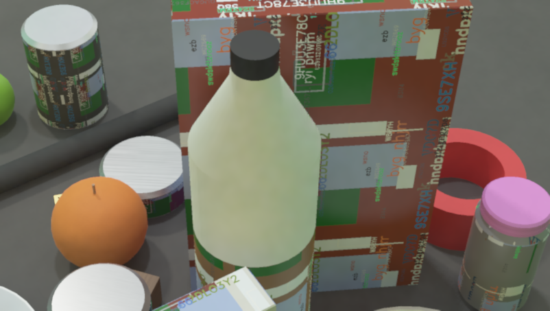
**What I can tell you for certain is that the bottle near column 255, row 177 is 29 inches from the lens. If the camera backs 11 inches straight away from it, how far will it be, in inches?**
40

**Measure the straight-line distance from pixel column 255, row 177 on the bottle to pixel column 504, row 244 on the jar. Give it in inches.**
12.8

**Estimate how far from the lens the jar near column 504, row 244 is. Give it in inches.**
36.7

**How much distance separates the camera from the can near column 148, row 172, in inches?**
43.6

